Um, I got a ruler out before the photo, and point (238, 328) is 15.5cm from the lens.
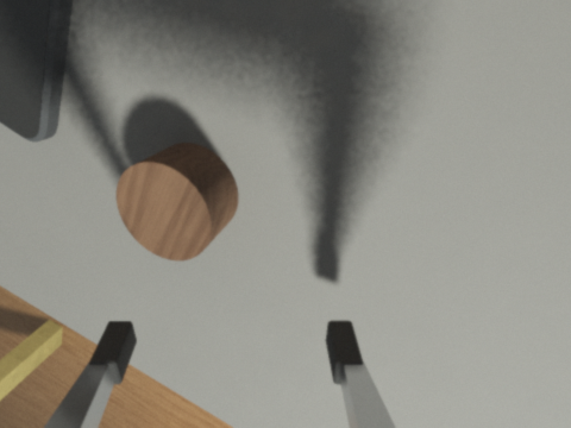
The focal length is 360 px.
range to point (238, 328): 15.5cm
